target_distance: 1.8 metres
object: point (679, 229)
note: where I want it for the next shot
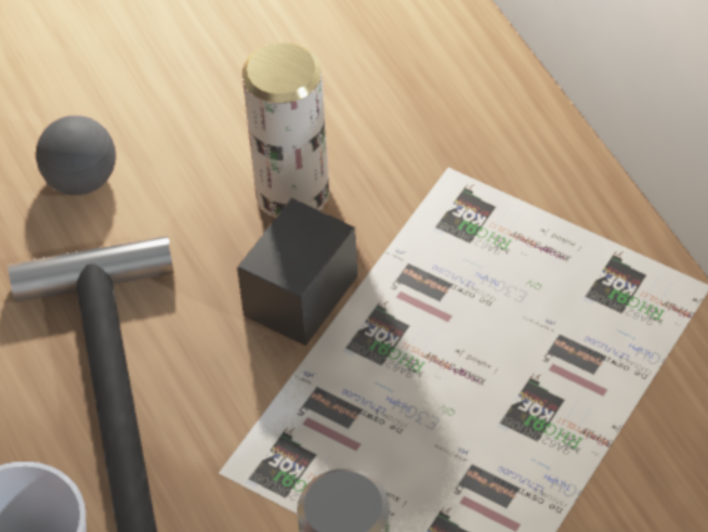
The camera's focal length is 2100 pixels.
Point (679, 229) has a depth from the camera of 1.67 metres.
